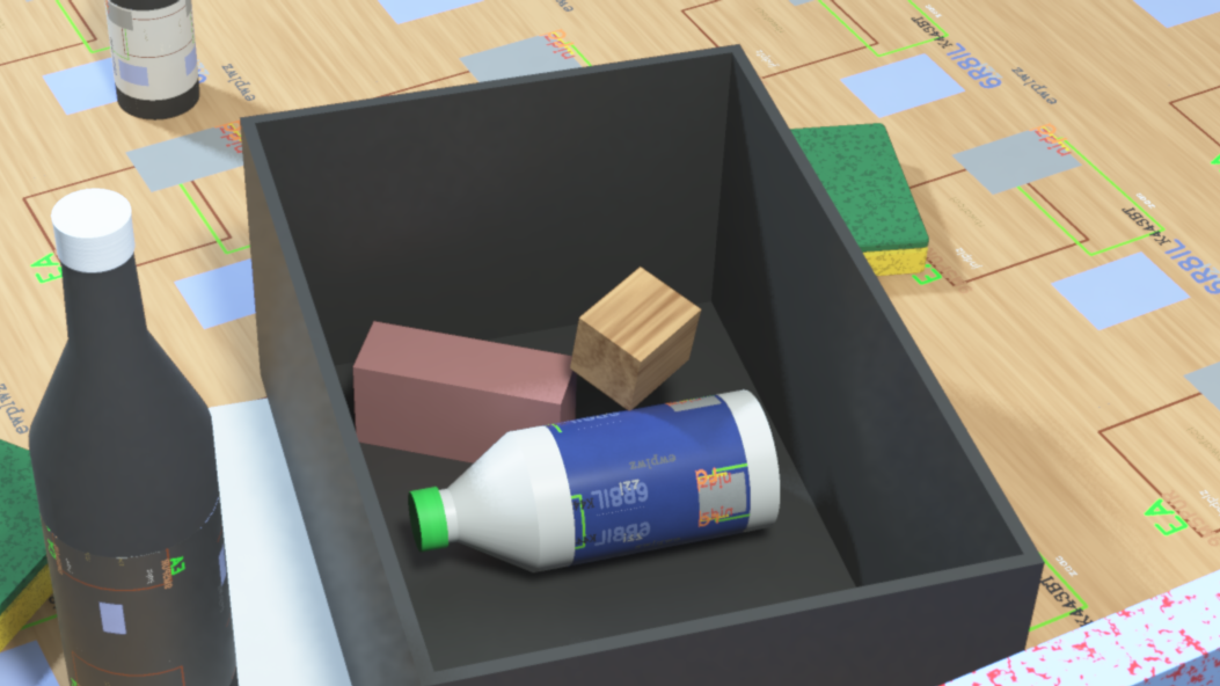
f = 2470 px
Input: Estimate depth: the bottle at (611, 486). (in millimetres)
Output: 1183 millimeters.
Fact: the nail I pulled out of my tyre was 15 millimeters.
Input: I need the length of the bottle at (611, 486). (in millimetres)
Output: 180 millimeters.
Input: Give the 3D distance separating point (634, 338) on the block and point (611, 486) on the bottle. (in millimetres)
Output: 73 millimeters.
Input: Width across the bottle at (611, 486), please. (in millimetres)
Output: 68 millimeters.
